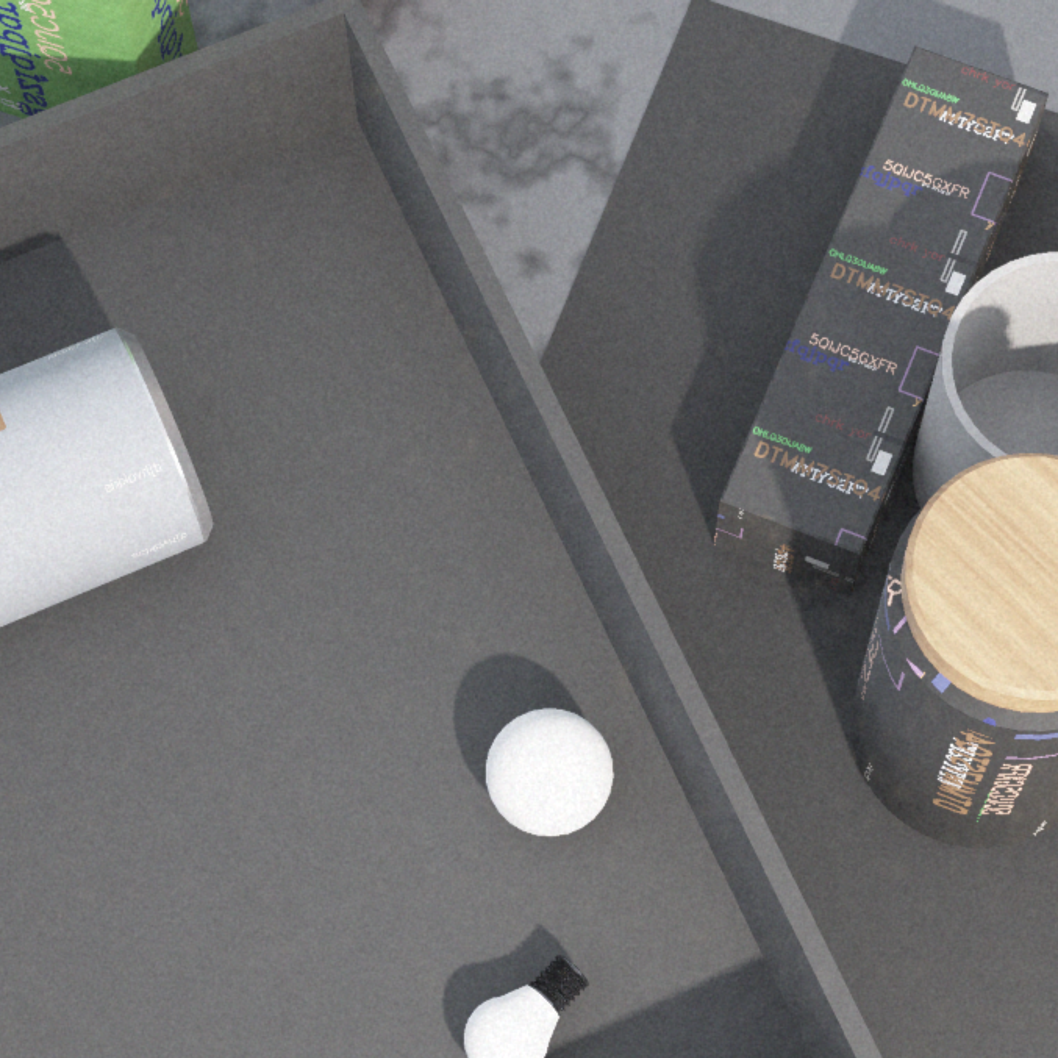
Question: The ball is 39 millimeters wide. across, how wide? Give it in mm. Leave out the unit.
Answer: 39

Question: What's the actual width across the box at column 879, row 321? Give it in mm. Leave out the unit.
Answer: 46

